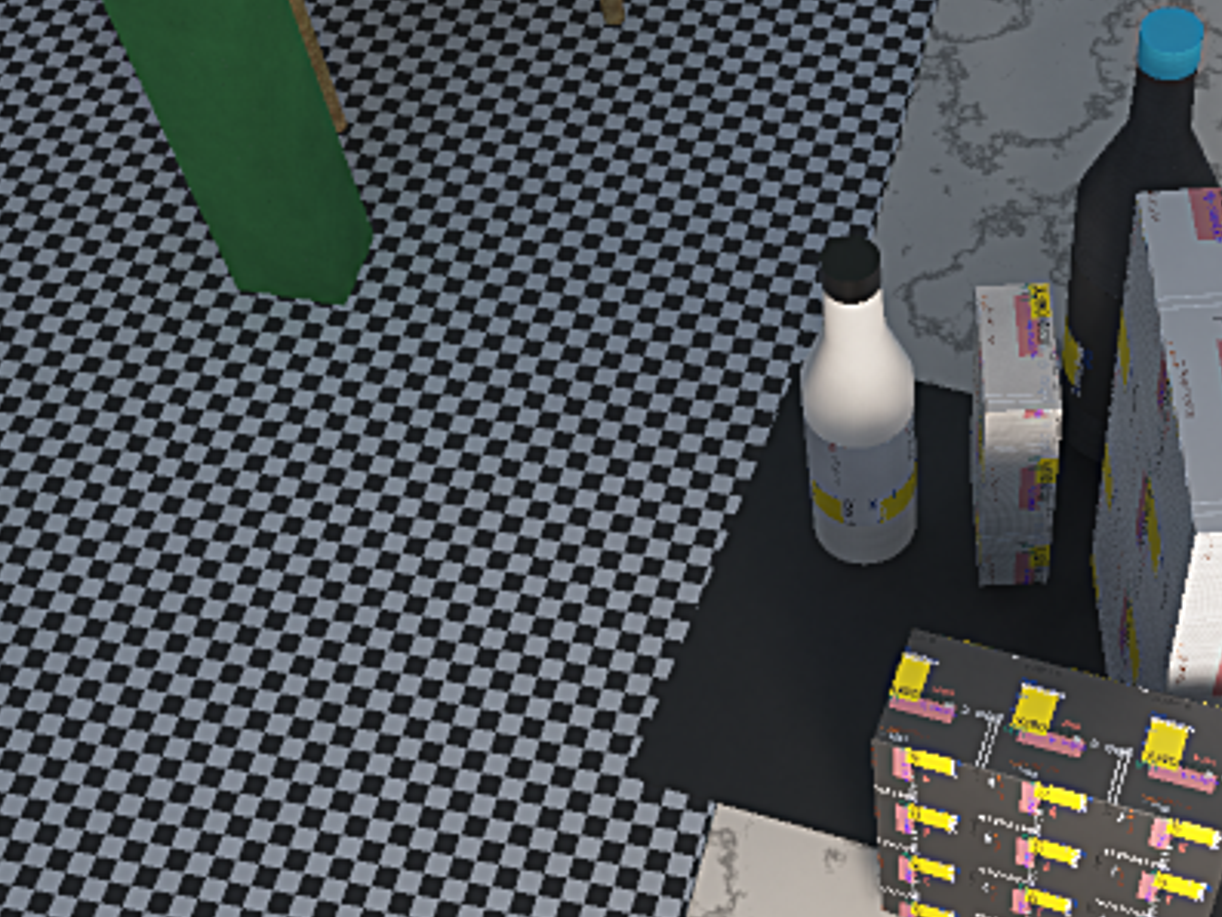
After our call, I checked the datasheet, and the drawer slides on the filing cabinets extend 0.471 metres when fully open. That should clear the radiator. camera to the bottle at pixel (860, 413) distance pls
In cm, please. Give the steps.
Physical span ~ 5.6 cm
Edges: (805, 399), (912, 397)
Span in pixels = sqrt((912 - 805)**2 + (399 - 397)**2) = 107 px
Focal length ~ 2010 px
Distance from the camera = focal length * physical span / span in pixels = 2010 * 5.6 / 107 = 105.2 cm
